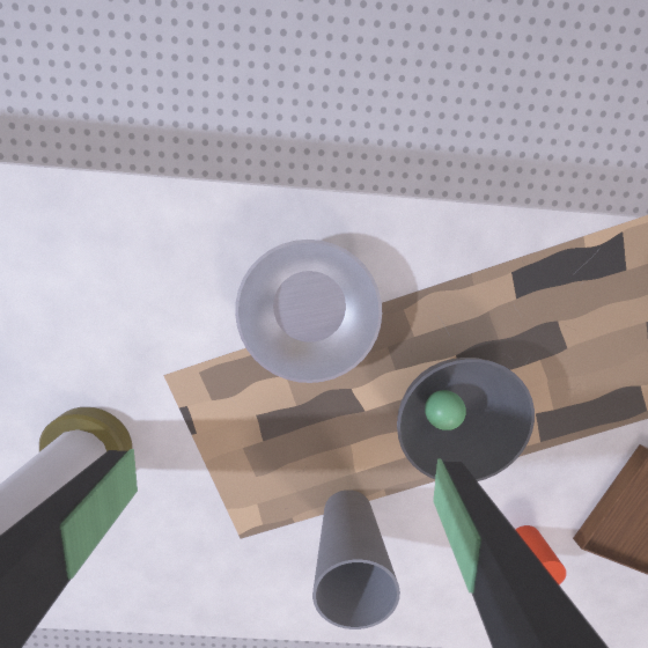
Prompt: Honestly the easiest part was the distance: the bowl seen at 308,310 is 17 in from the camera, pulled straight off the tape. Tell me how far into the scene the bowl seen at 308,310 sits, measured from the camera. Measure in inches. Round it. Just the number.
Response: 17

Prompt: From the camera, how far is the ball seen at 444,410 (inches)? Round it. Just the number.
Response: 16

